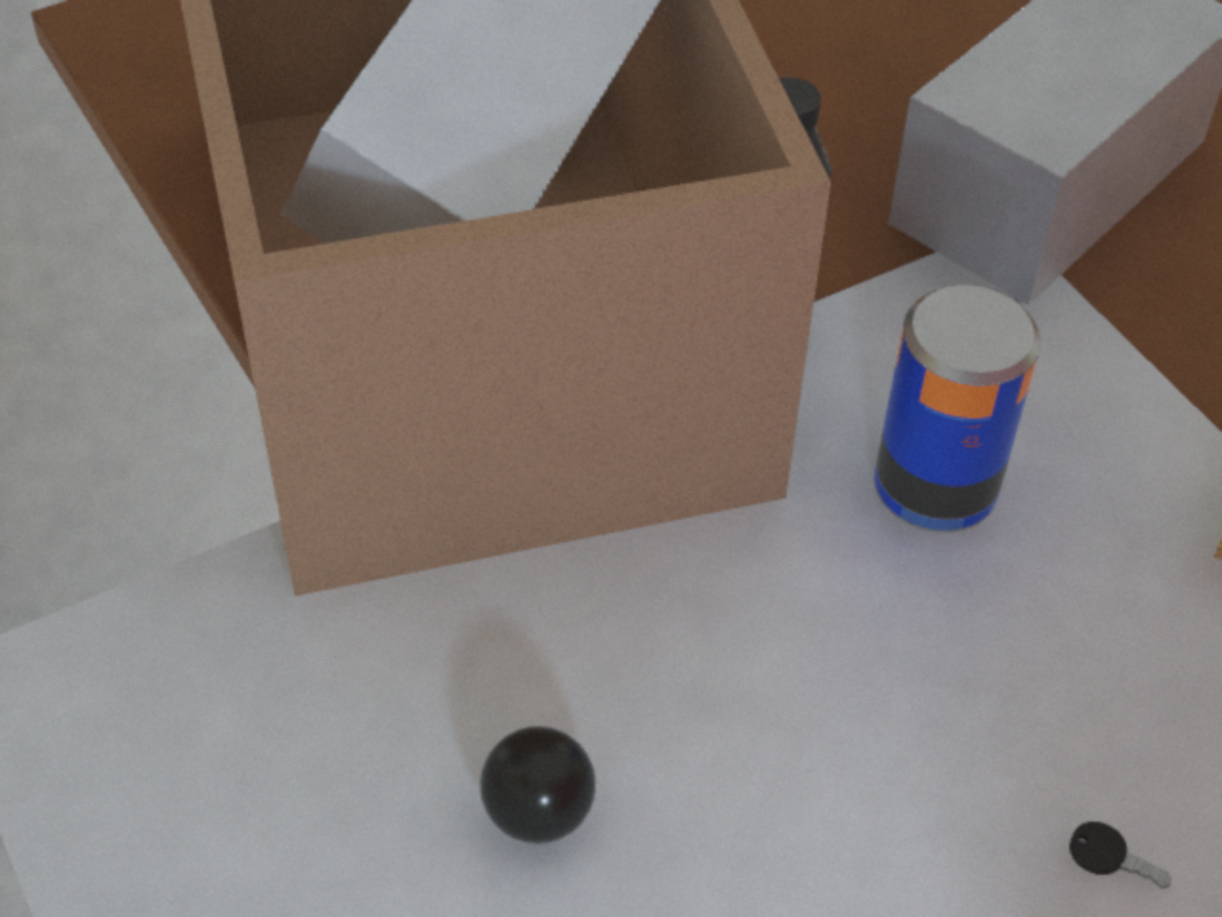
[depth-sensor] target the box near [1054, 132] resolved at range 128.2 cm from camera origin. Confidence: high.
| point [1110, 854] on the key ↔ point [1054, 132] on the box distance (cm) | 50.3 |
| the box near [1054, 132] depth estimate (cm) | 128.2 |
